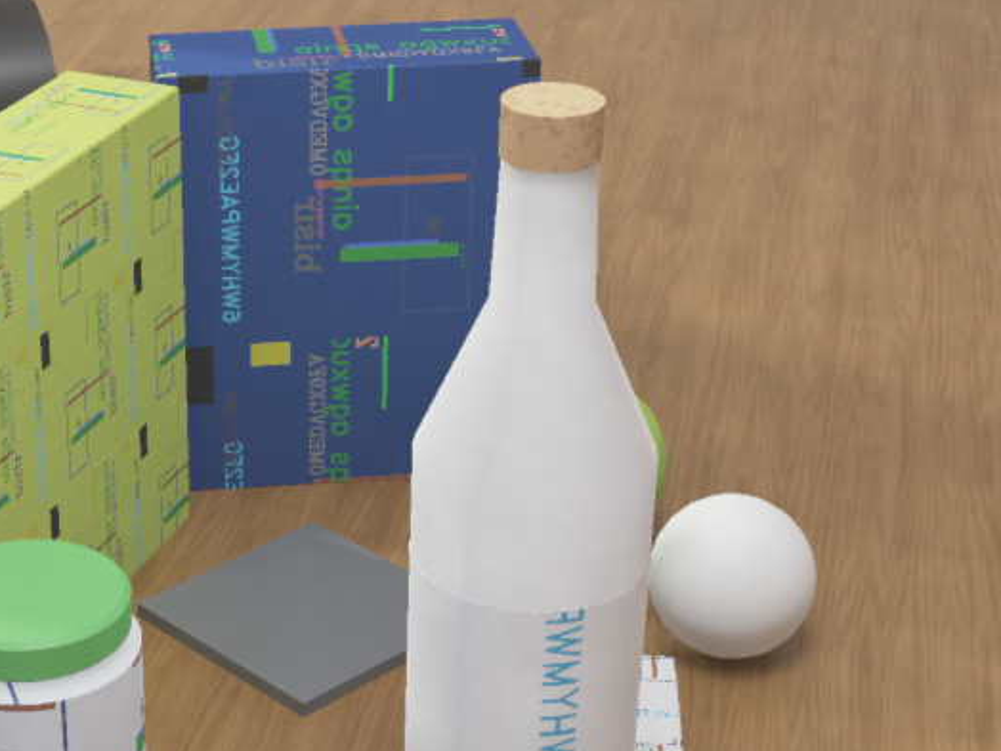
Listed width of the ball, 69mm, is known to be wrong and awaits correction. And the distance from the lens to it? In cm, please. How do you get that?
Physical size ≈ 6.5 cm
Opposite edges: (672, 517), (790, 634)
Size in pixels = sqrt((790 - 672)^2 + (634 - 517)^2) = 166 px
Focal length ≈ 2360 px
Distance = focal length * physical size / size in pixels = 2360 * 6.5 / 166 = 92.4 cm
